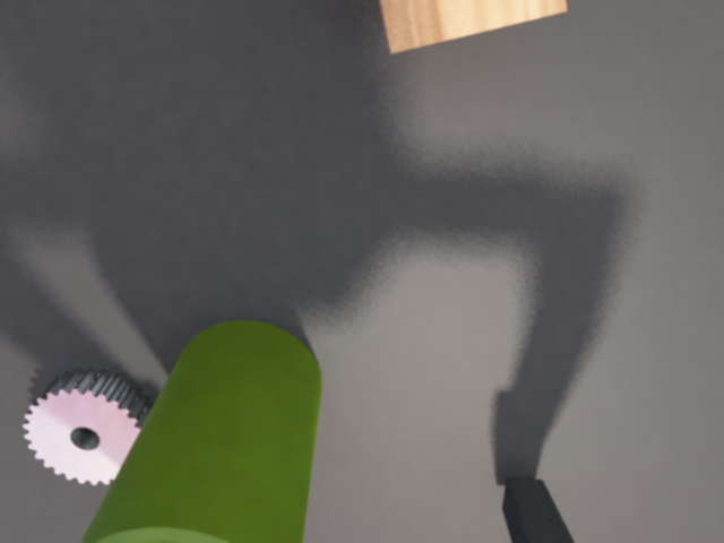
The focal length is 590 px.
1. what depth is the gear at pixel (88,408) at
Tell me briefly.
140 millimeters or so.
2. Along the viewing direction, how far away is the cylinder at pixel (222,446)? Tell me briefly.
Its depth is about 100 millimeters.
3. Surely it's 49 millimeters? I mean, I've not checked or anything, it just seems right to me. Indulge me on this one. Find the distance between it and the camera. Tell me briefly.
The depth is 100 millimeters.
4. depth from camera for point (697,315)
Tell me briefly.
Close to 137 millimeters.
